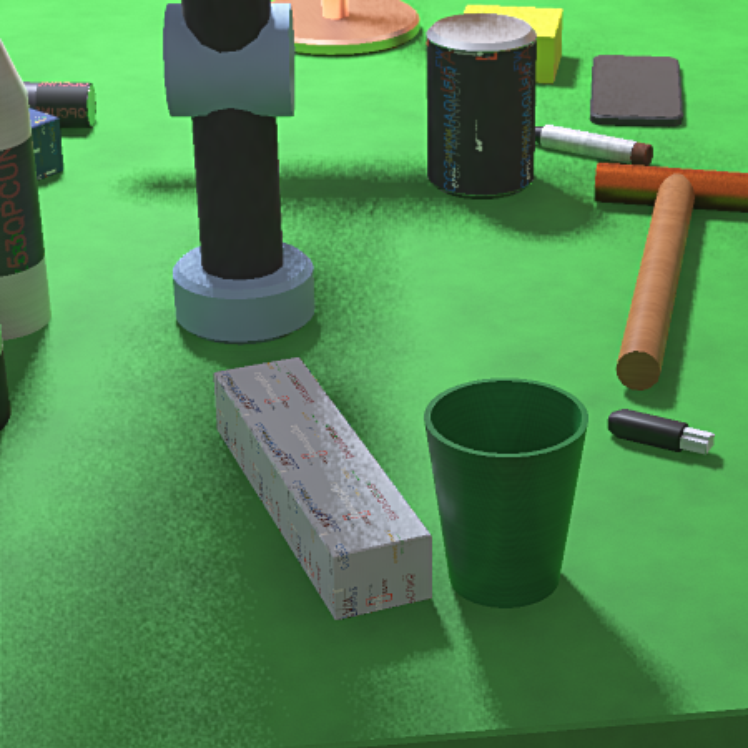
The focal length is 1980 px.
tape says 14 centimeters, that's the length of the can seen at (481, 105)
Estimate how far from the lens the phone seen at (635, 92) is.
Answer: 171 centimeters
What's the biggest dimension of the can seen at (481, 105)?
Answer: 14 centimeters
